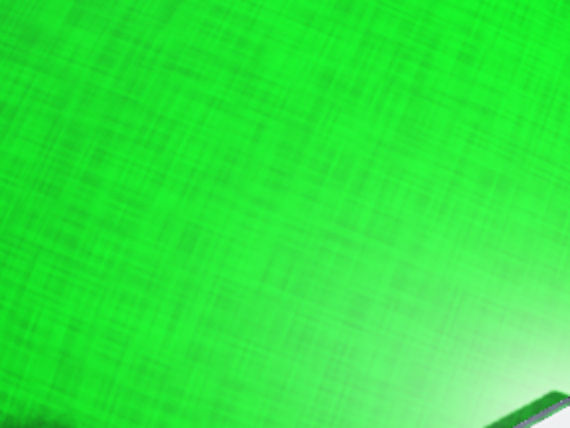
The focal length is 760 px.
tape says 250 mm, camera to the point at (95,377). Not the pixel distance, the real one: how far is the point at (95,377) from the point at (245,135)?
98 mm.
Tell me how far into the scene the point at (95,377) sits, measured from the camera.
250 mm.
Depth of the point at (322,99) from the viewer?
275 mm.
